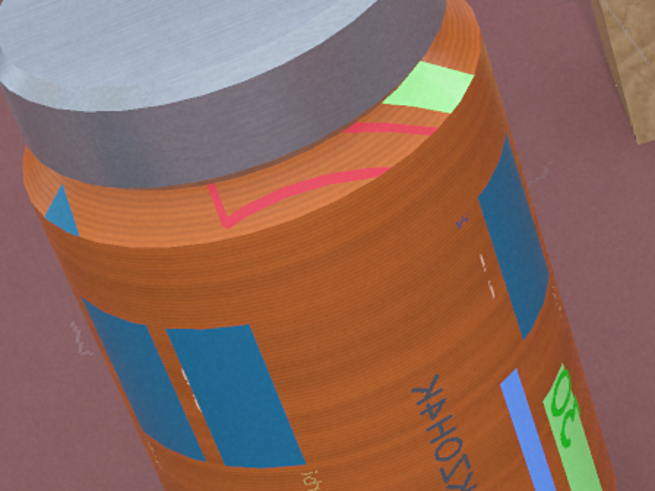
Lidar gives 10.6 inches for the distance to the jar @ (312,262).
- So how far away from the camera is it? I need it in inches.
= 10.6
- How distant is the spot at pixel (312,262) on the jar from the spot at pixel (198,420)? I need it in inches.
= 1.2
